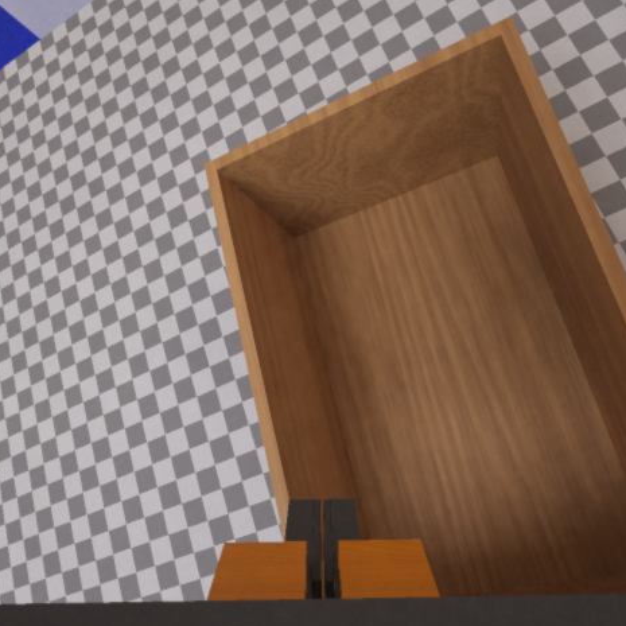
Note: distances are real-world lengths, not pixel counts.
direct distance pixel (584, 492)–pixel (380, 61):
248 mm
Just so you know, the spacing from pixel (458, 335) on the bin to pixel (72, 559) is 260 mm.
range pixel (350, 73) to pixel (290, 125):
118 mm
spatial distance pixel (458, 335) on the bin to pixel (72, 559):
260 mm
